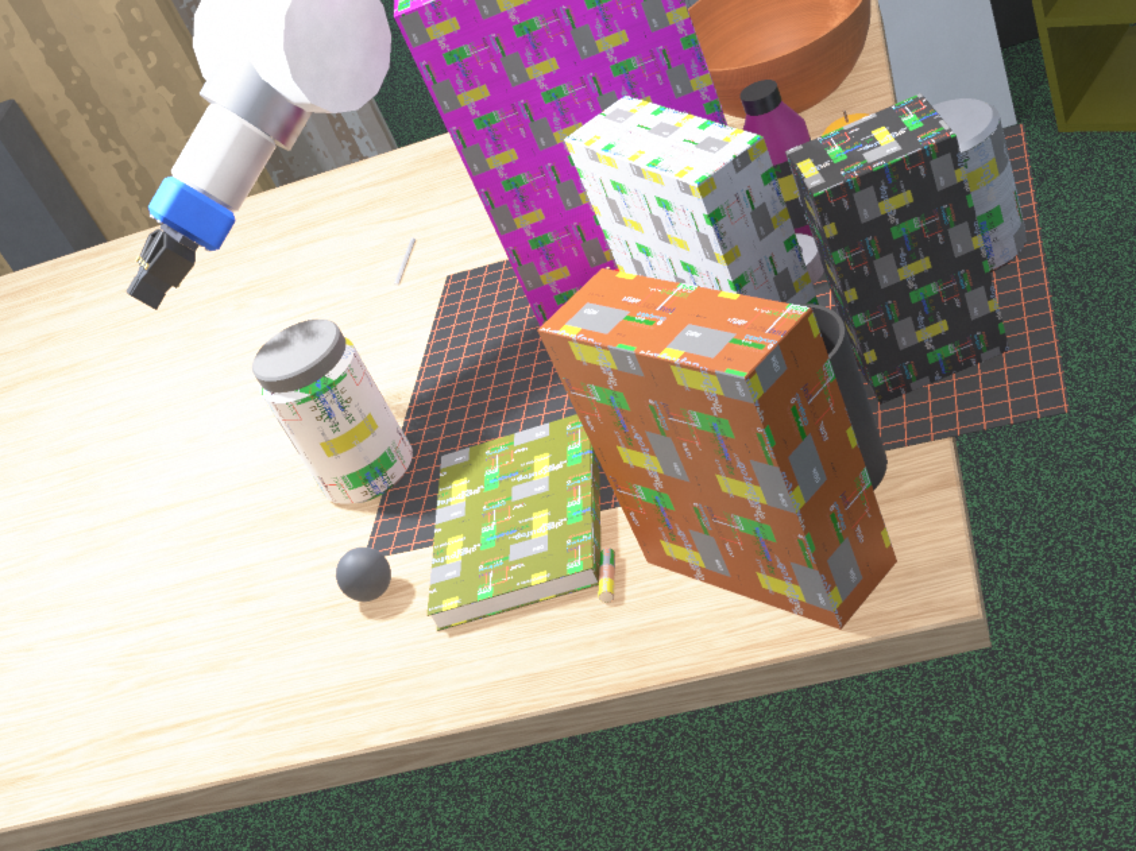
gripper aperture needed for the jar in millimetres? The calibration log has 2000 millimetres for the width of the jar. About 76 millimetres, going by the photo. Is 2000 millimetres a typo?
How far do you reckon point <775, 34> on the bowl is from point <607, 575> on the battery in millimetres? 696 millimetres
